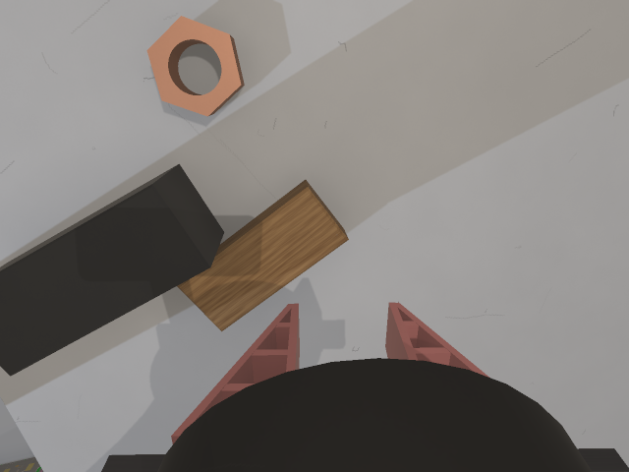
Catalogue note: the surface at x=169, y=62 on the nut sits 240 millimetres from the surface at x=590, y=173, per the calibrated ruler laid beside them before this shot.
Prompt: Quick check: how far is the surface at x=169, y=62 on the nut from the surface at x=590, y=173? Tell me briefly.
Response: 240 millimetres

